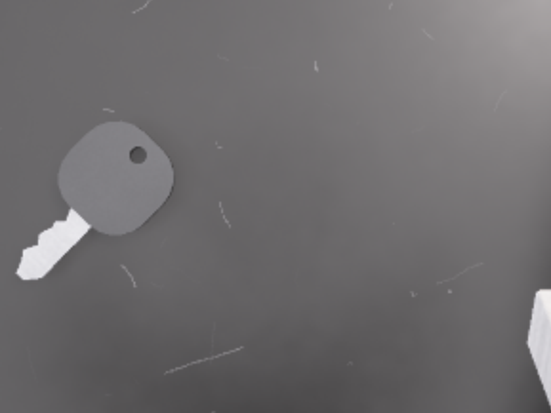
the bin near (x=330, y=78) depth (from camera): 18.8 centimetres
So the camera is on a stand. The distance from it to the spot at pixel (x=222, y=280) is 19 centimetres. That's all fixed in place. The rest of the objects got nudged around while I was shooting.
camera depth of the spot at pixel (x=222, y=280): 19 centimetres
